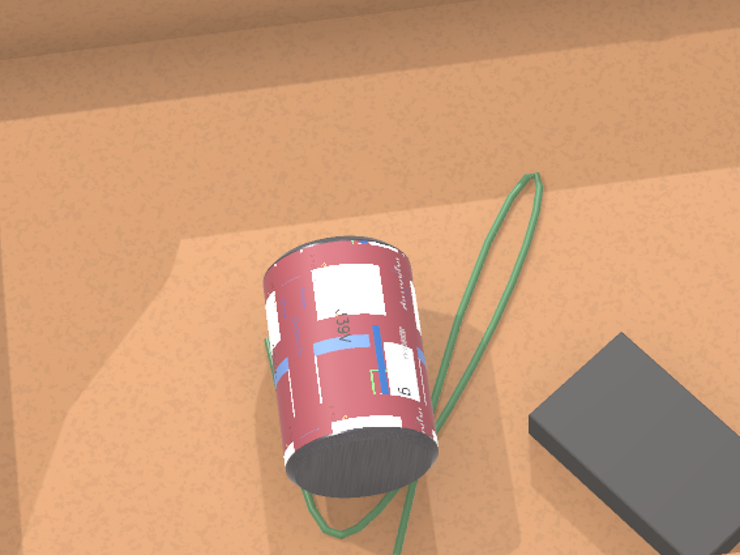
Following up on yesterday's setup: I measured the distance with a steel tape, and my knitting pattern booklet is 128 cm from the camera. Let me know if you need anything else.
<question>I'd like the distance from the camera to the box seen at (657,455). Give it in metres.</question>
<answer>about 1.3 meters</answer>
